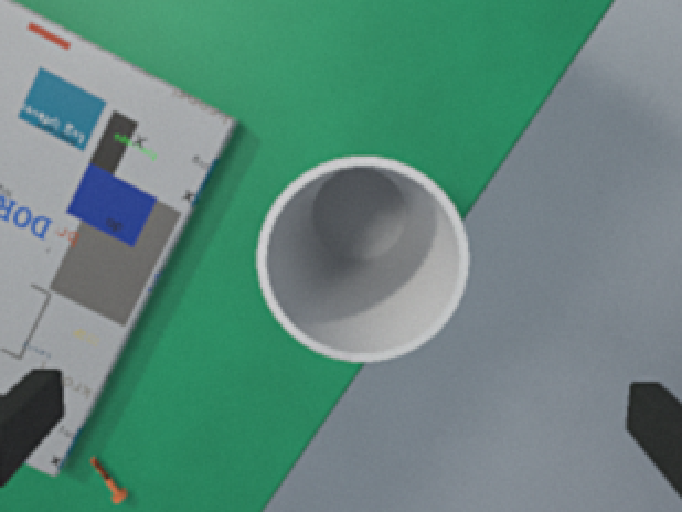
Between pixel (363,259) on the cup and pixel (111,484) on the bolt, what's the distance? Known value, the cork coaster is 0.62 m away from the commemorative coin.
0.17 m.
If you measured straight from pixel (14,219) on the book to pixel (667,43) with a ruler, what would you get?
1.2 m.
